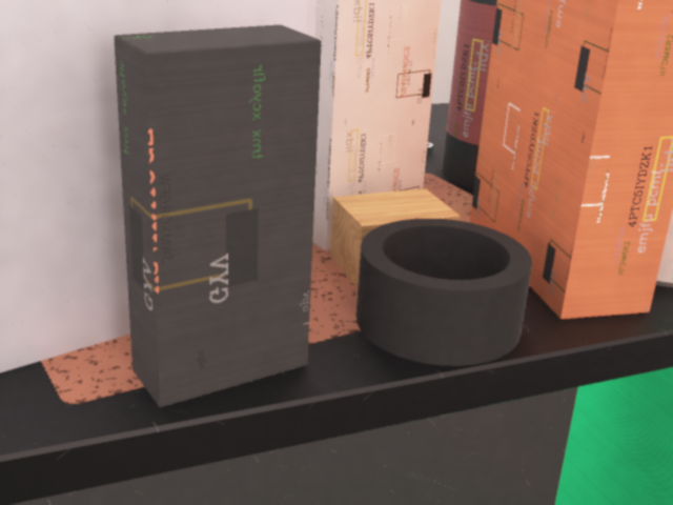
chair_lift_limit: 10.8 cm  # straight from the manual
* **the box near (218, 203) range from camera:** 41.6 cm
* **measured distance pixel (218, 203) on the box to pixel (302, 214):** 4.9 cm
